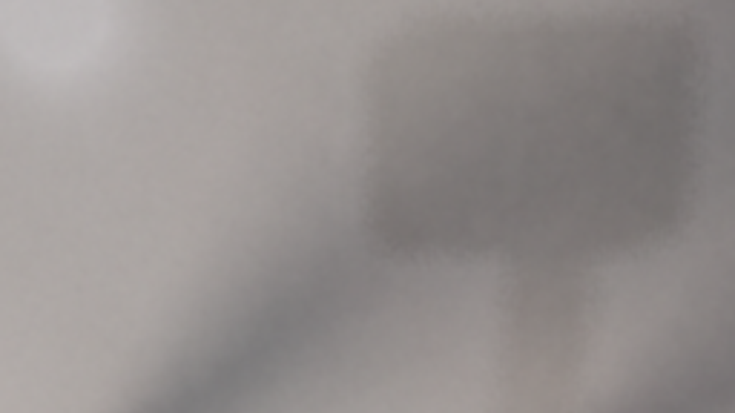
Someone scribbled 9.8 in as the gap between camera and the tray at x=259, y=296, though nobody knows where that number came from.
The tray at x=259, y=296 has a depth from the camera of 6.1 in.
